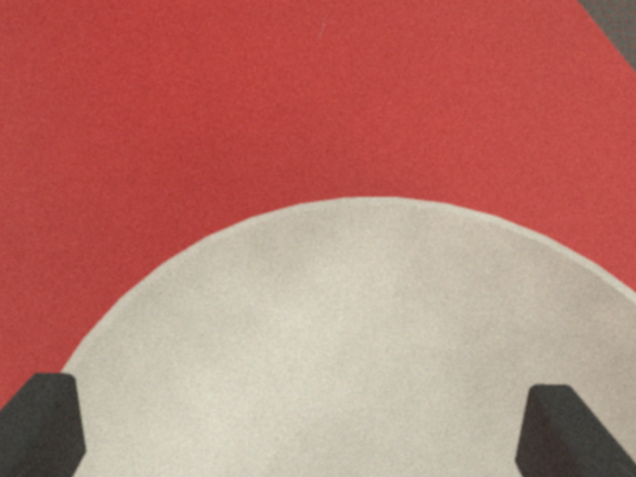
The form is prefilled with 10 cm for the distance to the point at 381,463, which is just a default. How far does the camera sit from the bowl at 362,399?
roughly 19.2 cm
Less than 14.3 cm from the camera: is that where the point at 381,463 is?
nope
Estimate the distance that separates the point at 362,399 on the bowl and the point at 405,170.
roughly 11.1 cm
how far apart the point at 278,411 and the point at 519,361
roughly 7.9 cm
